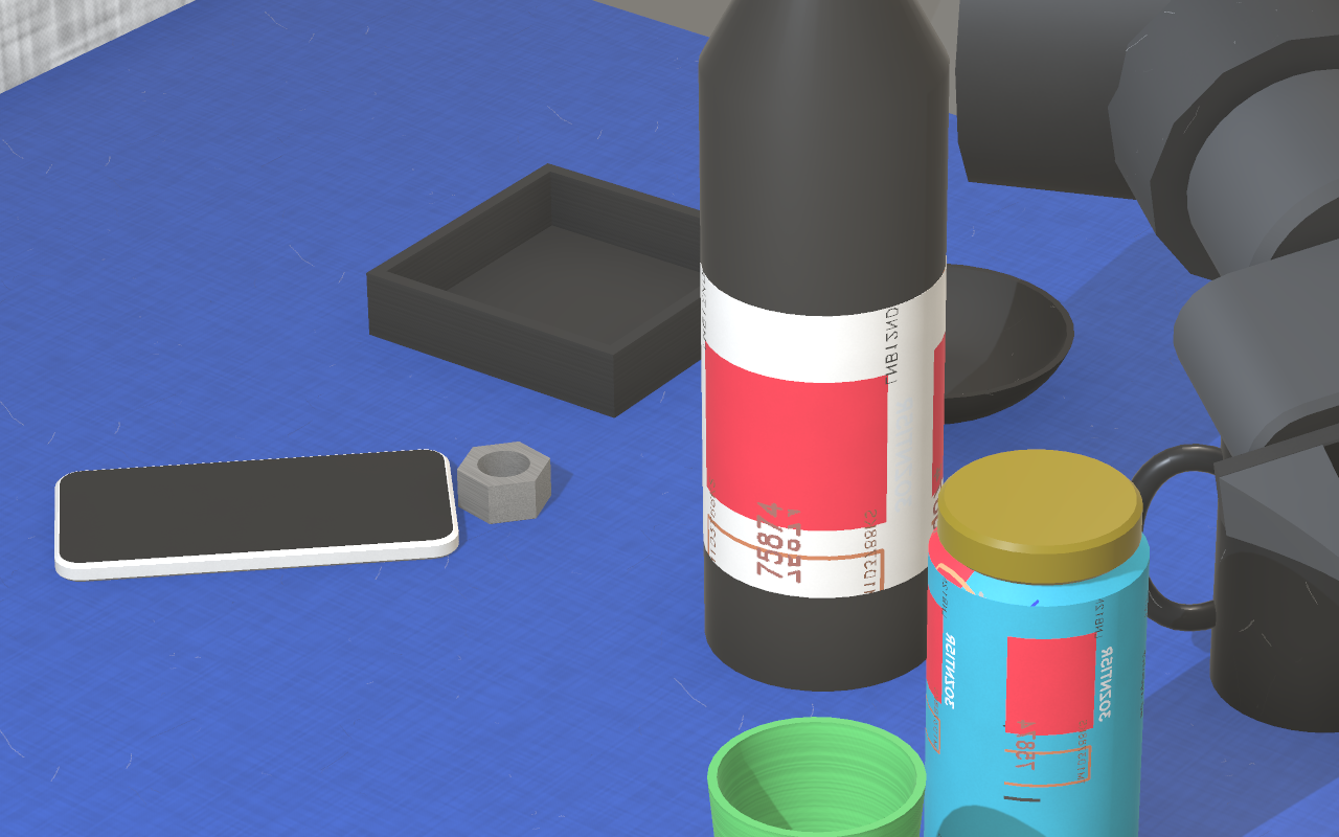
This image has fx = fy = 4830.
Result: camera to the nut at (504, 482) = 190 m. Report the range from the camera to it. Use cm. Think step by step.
190 m can't be right, so I'll go by the picture.
Real size ≈ 3.7 cm
Endpoints: (457, 486), (551, 479)
Size in the image = √((551 - 457)² + (486 - 479)²) = 94 px
Depth = focal length × real size / size in the image = 4830 × 3.7 / 94 = 190.1 cm
